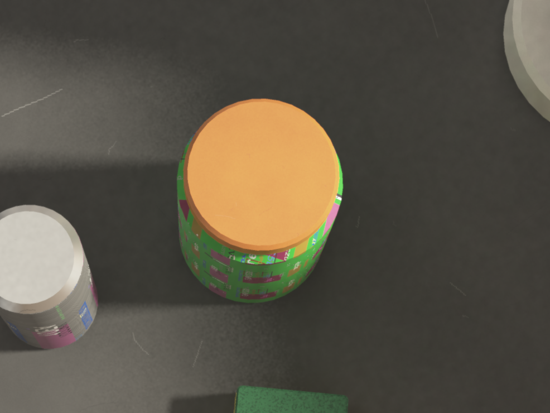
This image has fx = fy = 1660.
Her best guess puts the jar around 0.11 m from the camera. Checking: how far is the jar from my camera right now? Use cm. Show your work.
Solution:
Actual size: about 7.9 cm
Opposite edges: (178, 204), (341, 197)
Size in the image = sqrt((341 - 178)^2 + (204 - 197)^2) = 163 px
Distance from the camera = focal length * actual size / size in the image = 1660 * 7.9 / 163 = 80.5 cm
